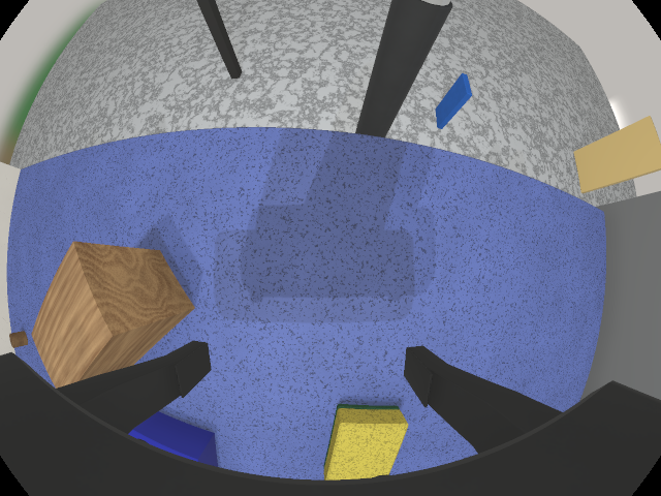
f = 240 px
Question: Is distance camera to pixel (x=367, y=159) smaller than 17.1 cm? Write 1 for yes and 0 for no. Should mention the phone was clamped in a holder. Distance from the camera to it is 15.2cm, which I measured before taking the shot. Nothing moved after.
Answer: 1

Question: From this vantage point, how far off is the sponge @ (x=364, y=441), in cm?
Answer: 11.6 cm

